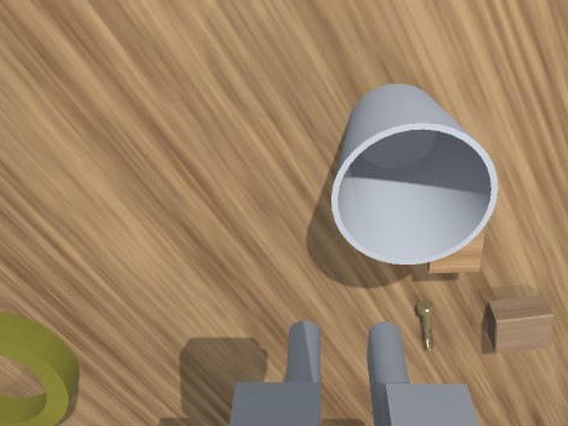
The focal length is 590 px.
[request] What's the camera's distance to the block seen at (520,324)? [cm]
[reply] The camera sees the block seen at (520,324) at a depth of 38 cm.
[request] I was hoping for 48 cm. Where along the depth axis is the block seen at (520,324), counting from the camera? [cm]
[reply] The camera sees the block seen at (520,324) at a depth of 38 cm.
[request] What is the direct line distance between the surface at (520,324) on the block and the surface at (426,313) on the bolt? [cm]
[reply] From the surface at (520,324) on the block to the surface at (426,313) on the bolt it is 6 cm.
